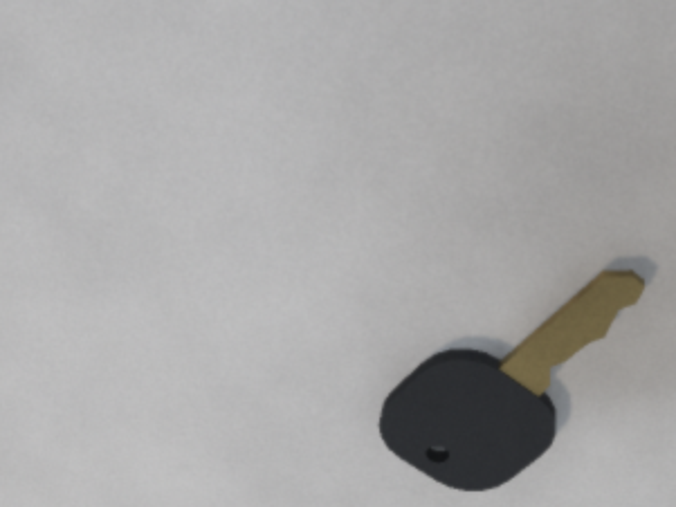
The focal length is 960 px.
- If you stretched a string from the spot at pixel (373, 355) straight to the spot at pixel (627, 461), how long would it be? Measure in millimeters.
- My estimate is 48 millimetres.
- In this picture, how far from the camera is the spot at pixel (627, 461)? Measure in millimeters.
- Depth: 156 millimetres.
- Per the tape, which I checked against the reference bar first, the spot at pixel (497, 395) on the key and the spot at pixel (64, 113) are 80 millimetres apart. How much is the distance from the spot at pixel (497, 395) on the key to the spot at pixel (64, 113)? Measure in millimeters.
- 80 millimetres, going by the figure you gave.
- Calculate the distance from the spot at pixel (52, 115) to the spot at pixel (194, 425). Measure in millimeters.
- I get 61 millimetres.
